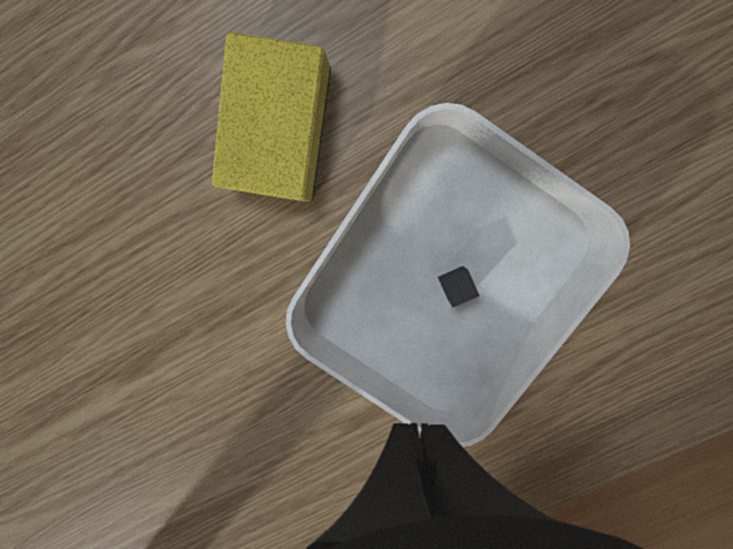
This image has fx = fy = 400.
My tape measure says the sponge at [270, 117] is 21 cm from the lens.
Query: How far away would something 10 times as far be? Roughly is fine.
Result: That comes to 210 cm.
